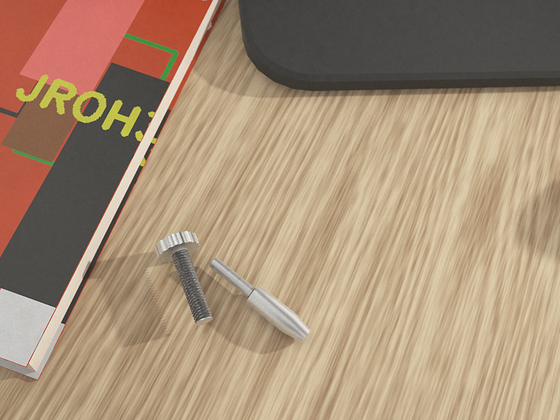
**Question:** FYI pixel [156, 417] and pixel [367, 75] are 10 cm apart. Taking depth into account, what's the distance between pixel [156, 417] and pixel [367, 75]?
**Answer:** 10 cm

